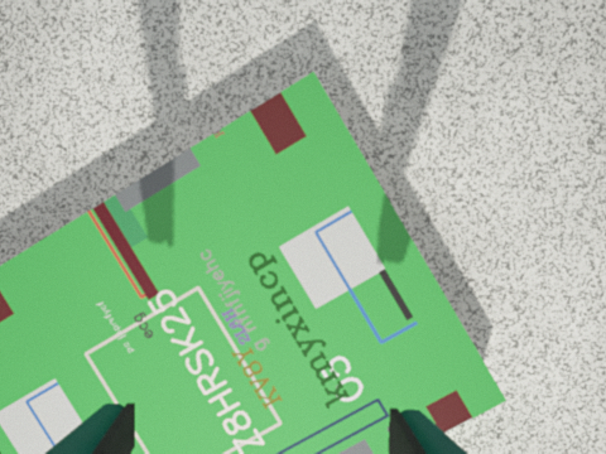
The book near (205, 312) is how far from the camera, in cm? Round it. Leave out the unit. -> 17
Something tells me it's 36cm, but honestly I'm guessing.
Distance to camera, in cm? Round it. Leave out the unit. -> 17
